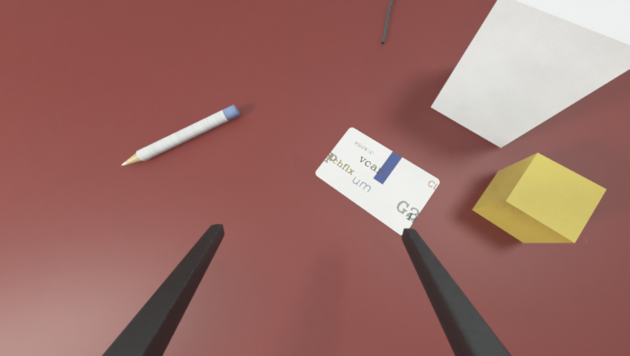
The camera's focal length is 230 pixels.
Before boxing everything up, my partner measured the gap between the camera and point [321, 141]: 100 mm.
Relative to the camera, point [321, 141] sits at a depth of 100 mm.
